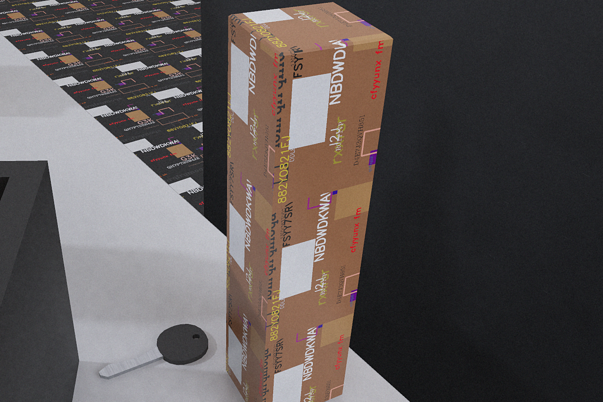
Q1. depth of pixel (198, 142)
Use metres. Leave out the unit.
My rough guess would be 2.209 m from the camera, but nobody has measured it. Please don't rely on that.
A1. 1.833

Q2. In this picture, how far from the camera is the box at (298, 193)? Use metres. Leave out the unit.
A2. 0.267

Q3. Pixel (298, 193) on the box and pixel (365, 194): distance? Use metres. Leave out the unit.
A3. 0.033

